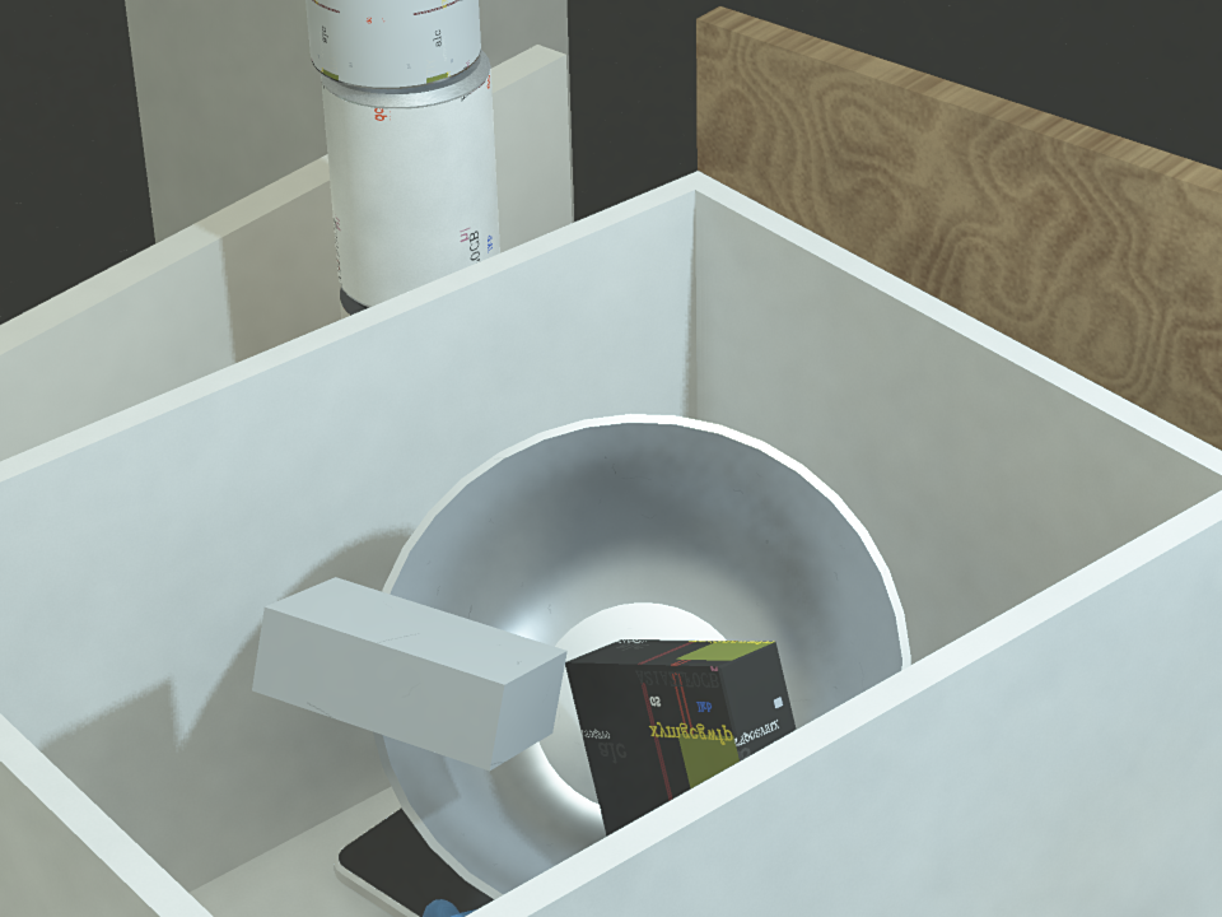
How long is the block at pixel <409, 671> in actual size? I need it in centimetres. 10.3
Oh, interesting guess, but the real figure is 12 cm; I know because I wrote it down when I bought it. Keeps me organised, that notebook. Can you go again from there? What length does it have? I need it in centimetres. 12
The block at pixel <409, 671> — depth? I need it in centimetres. 110
